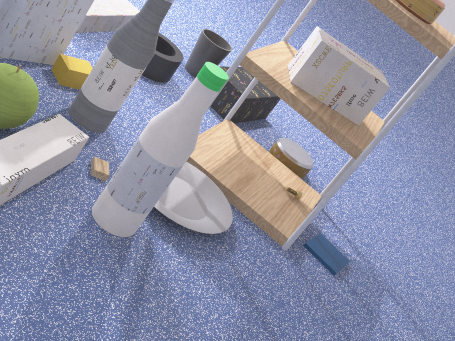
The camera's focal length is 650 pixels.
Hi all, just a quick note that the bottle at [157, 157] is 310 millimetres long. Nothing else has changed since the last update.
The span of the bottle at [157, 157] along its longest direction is 310 millimetres.
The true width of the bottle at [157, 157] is 77 millimetres.
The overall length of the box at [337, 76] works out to 188 millimetres.
